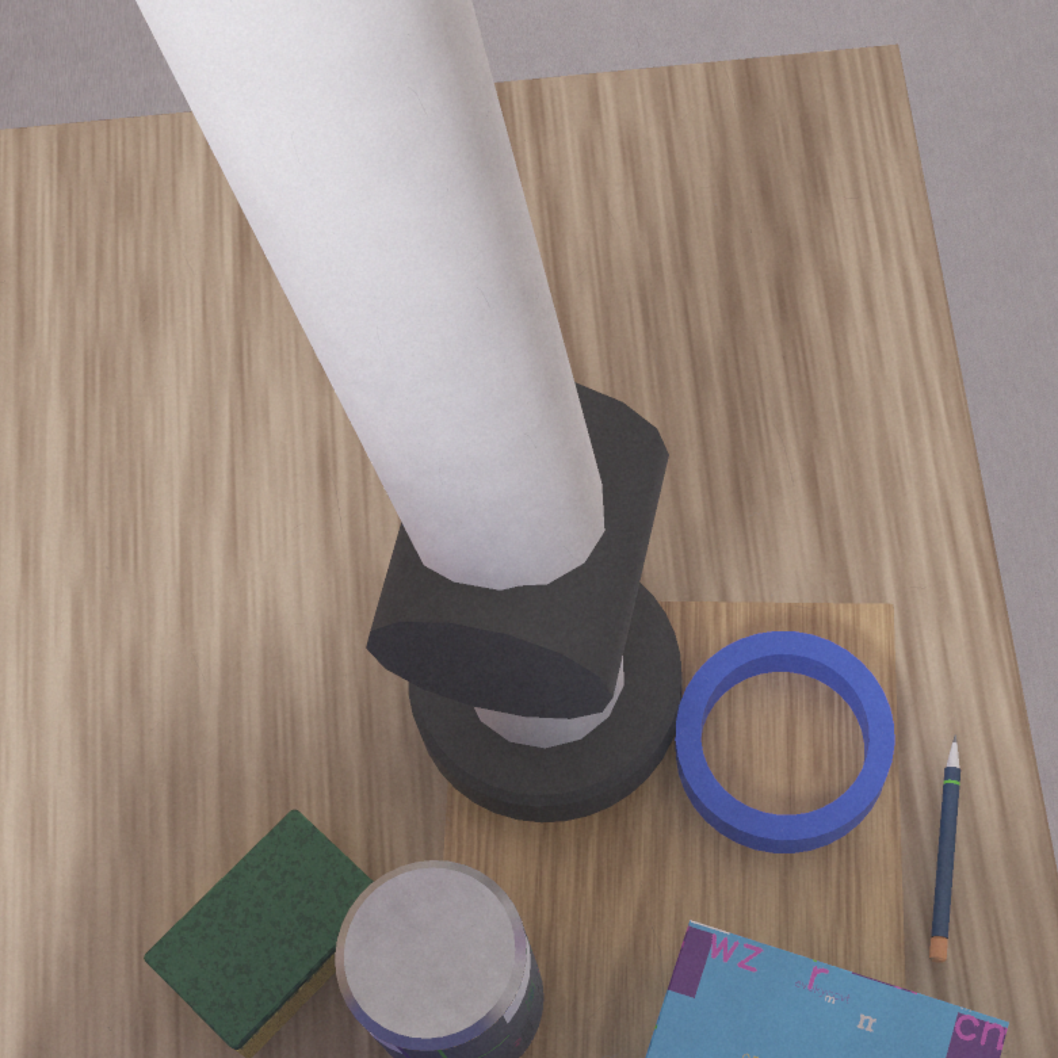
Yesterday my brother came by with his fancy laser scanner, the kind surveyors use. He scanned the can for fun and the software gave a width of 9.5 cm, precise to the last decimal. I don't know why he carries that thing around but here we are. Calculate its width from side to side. 9.5 cm
